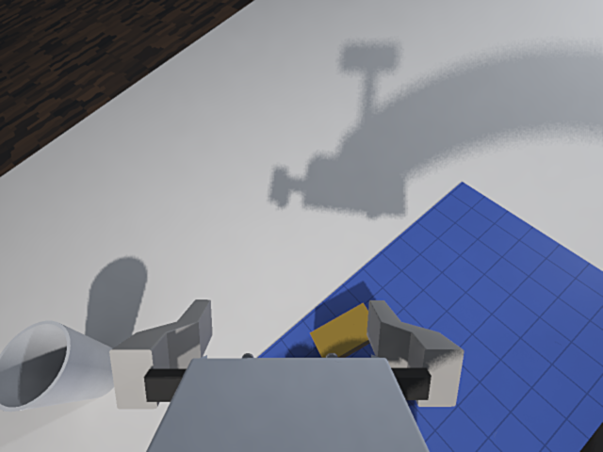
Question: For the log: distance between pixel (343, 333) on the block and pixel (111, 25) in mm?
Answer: 2819 mm

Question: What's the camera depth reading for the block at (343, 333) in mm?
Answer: 284 mm

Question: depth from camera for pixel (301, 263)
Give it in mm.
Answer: 359 mm

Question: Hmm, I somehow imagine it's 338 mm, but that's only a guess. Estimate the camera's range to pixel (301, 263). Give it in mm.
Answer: 359 mm

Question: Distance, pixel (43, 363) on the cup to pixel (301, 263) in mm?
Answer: 272 mm

